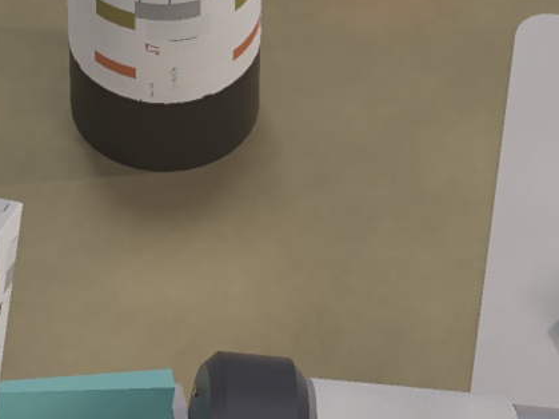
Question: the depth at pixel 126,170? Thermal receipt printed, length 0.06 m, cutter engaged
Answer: Close to 2.12 m.

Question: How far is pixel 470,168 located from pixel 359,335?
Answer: Around 0.1 m, point to point.

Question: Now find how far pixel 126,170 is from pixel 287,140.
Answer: Around 0.07 m, point to point.

